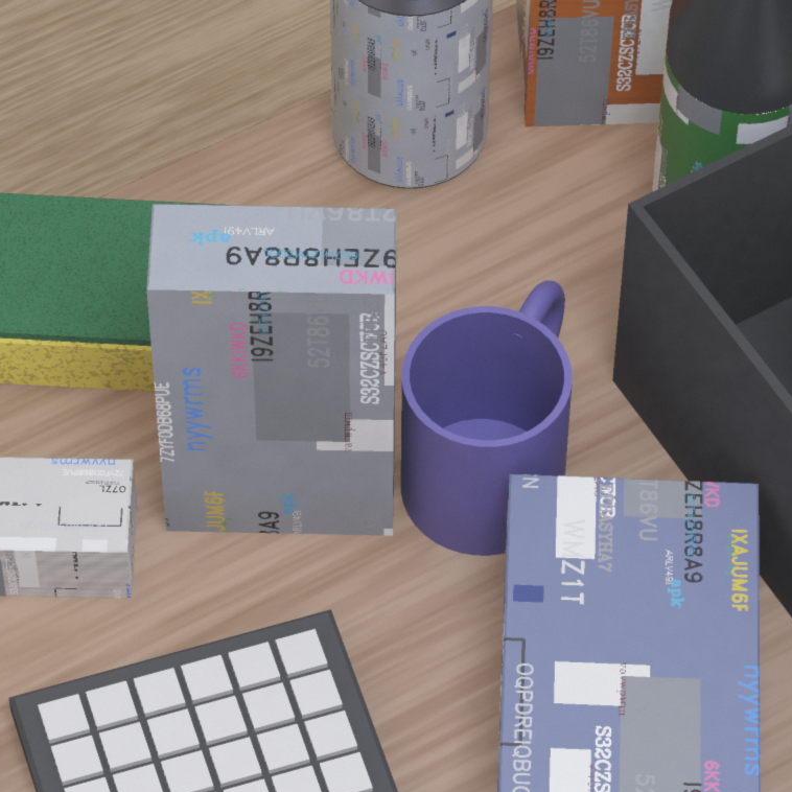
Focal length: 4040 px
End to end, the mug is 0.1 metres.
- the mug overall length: 0.1 metres.
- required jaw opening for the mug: 0.06 metres.
